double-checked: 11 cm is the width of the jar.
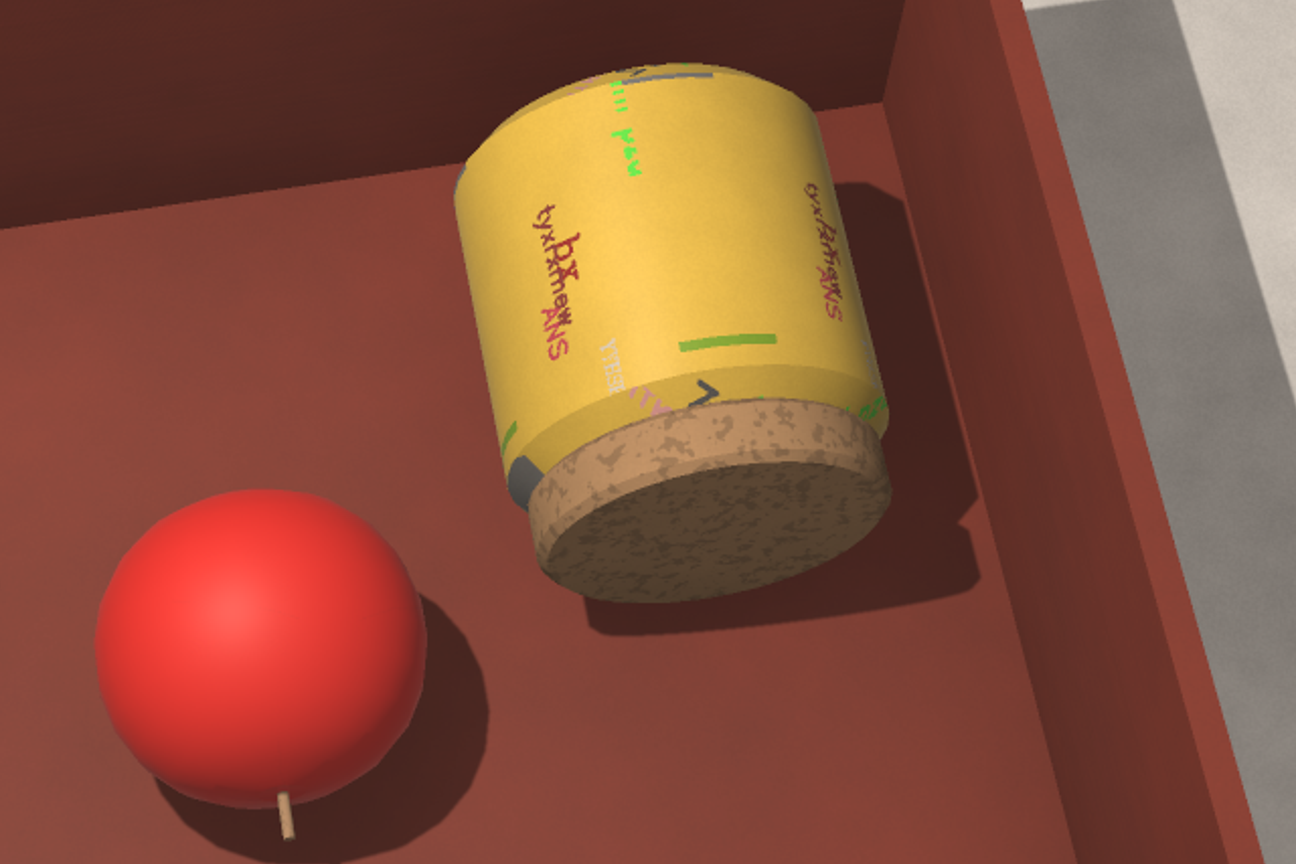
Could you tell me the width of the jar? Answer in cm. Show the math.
Real span = 11.0 cm (given)
No estimate is needed, so the answer is 11.0 cm.
